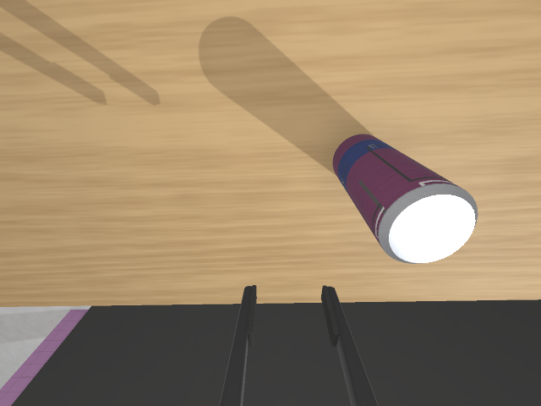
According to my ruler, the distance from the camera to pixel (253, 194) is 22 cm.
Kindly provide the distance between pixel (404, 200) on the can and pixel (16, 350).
186.4 cm
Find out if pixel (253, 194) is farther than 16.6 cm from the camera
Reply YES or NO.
YES
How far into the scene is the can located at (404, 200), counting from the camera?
10.2 cm
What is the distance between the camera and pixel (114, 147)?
20.2 cm
